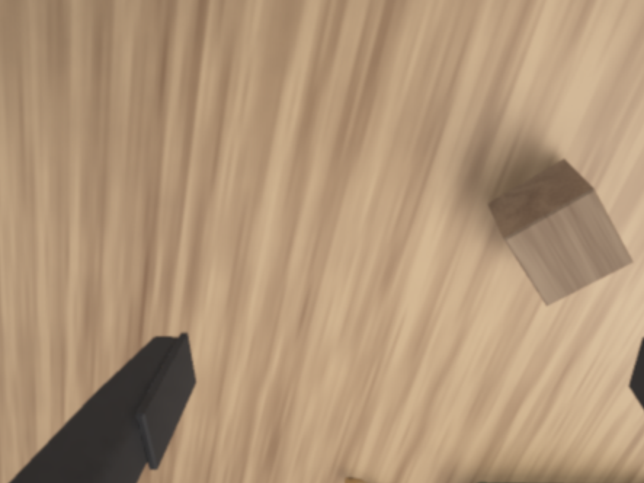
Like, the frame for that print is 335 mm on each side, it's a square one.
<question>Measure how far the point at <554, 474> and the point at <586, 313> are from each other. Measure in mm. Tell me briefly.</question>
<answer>Just about 99 mm.</answer>
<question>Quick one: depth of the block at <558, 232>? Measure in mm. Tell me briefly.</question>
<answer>Close to 163 mm.</answer>
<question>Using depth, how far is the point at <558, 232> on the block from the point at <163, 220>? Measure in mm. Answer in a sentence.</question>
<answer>It's about 150 mm.</answer>
